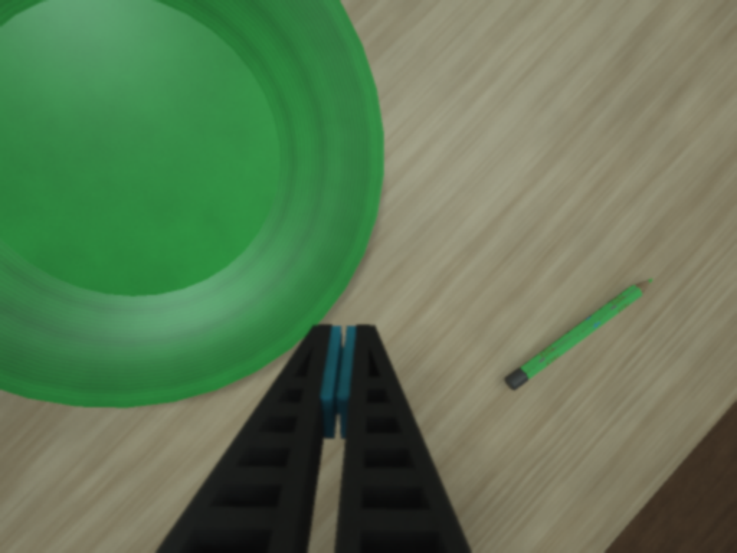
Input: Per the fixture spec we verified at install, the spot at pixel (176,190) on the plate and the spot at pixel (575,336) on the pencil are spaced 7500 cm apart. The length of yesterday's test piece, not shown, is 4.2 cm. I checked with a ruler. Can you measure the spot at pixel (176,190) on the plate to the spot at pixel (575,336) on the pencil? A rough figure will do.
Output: That 7500 cm doesn't fit this picture. I'd estimate 25 cm.
